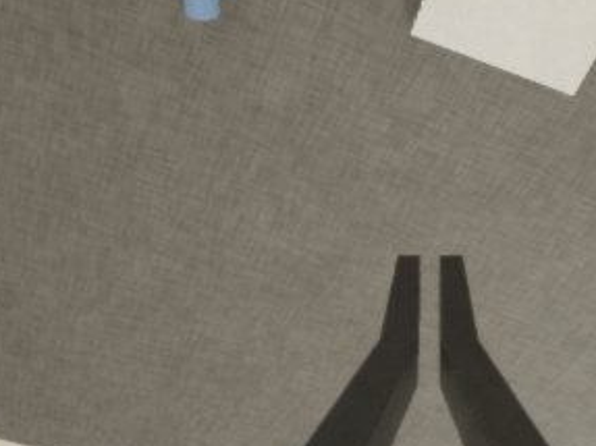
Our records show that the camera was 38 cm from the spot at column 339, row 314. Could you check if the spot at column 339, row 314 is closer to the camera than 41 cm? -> Yes
